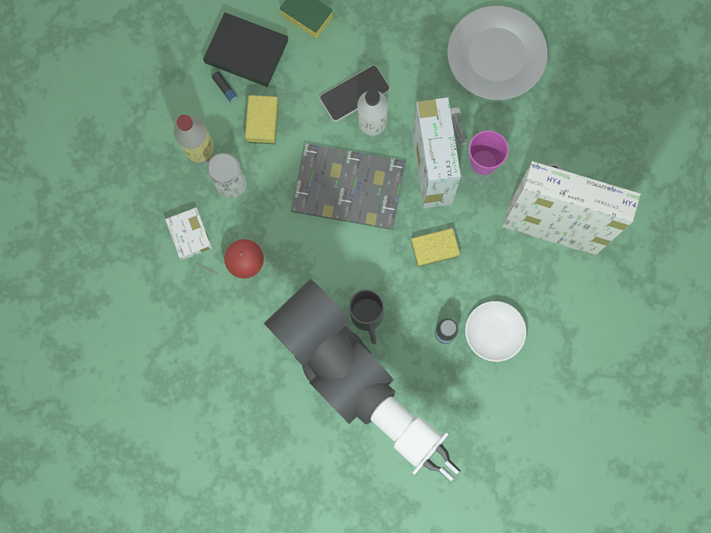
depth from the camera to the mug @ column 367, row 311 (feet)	6.8
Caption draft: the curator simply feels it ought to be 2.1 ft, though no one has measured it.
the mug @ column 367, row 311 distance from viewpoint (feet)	6.8
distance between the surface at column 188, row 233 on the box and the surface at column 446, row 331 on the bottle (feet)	1.9
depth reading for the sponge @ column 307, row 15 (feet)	7.1
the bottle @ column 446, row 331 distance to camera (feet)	6.5
